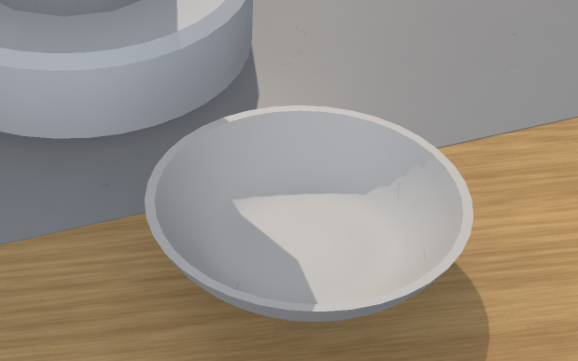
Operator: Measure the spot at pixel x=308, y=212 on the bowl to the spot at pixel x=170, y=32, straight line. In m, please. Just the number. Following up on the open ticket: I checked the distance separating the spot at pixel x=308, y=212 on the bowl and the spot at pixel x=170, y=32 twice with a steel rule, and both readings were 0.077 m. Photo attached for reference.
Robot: 0.077
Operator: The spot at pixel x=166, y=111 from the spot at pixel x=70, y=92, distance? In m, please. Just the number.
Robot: 0.035
